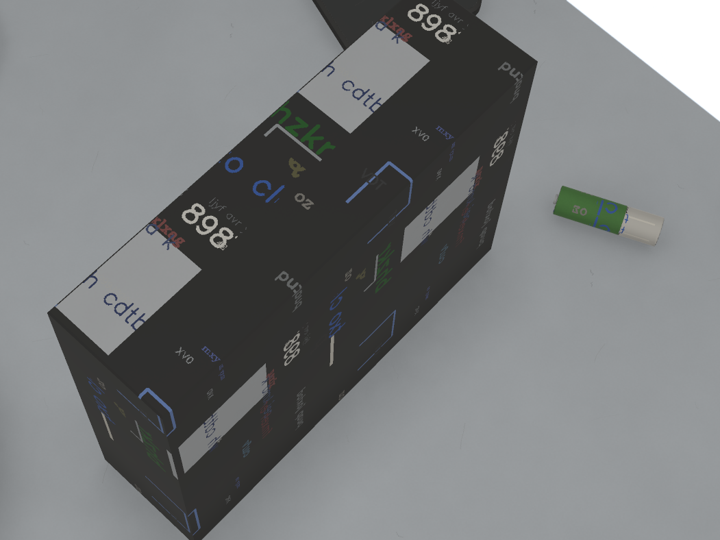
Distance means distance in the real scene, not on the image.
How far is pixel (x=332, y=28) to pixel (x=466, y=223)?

approx. 165 mm

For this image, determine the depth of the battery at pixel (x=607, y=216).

approx. 662 mm

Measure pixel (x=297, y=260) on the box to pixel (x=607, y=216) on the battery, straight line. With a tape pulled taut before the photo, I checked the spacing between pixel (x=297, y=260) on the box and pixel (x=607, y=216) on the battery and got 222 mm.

222 mm

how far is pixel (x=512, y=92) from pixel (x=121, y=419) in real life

approx. 189 mm

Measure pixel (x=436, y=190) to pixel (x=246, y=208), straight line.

approx. 79 mm

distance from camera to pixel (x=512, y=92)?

approx. 529 mm

